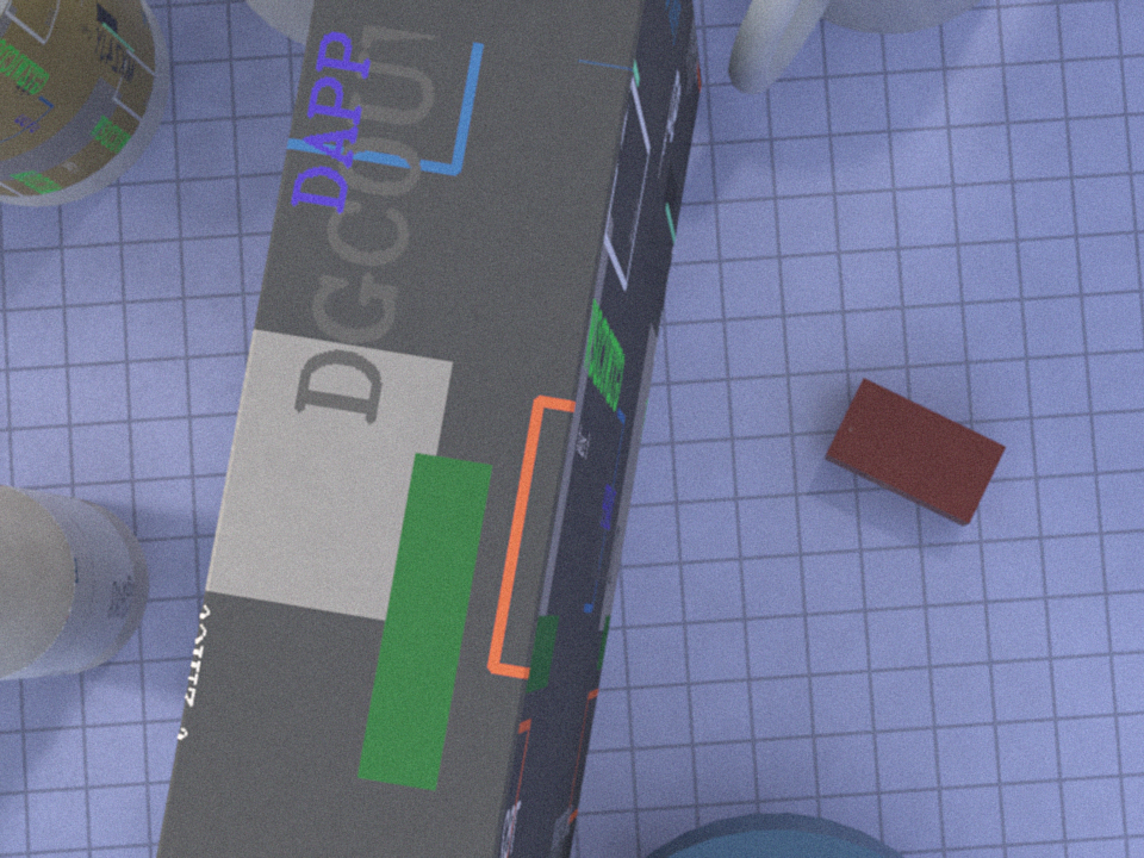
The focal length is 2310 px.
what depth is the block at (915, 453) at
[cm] Close to 58.5 cm.
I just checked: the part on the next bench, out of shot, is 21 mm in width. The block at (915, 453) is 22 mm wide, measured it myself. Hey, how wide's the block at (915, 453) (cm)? Based on your figure, 2.2 cm.
